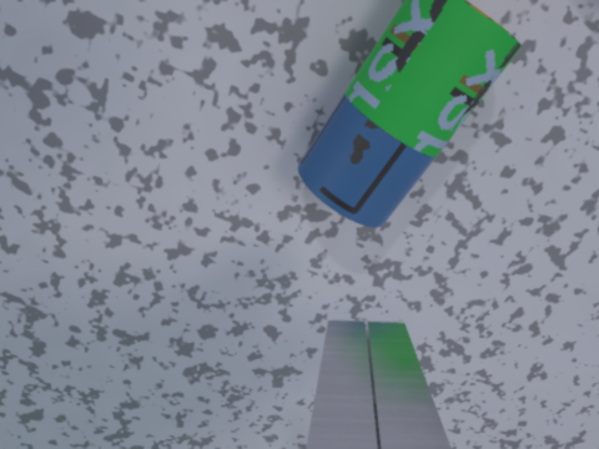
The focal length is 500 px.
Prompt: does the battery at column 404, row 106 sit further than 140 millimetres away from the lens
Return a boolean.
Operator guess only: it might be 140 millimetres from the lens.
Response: False

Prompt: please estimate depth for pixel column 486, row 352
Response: Roughly 172 millimetres.

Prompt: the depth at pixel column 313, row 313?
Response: It's 161 millimetres away.

